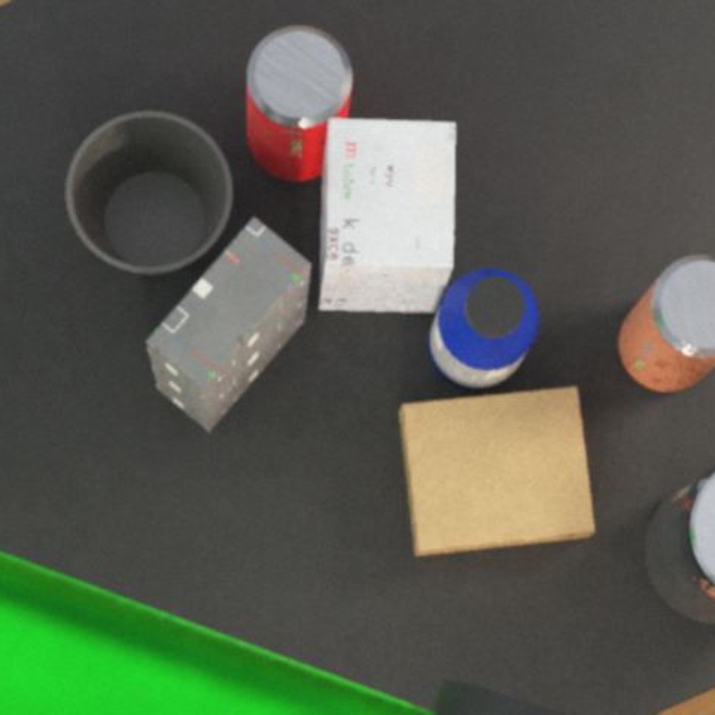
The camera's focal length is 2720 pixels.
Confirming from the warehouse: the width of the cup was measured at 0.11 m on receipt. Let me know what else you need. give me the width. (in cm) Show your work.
True size = 11.0 cm, as given
So the width is 11.0 cm.
